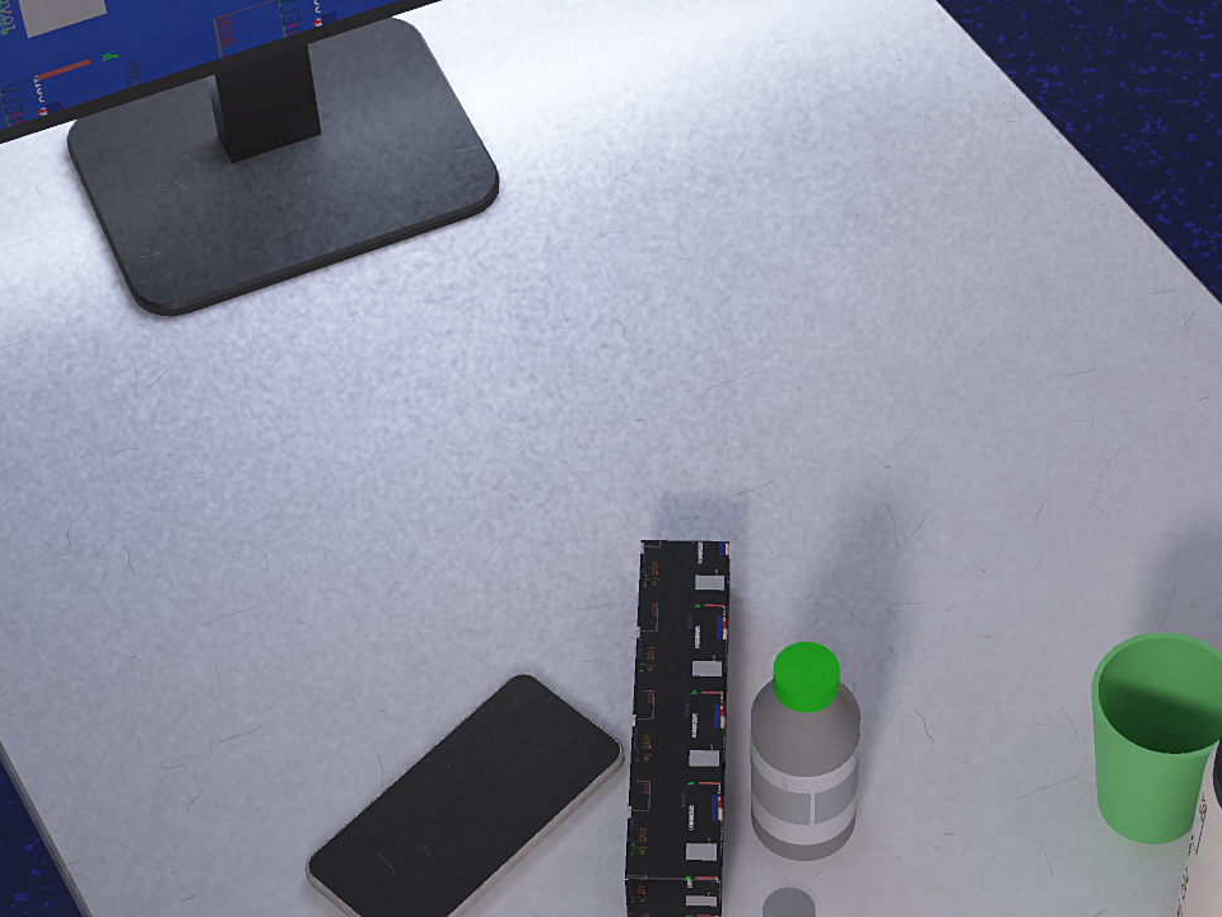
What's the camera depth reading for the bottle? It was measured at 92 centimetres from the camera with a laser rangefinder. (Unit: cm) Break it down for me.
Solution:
Distance = 92.0 cm (your figure)
No estimate is needed, so the answer is 92.0 cm.
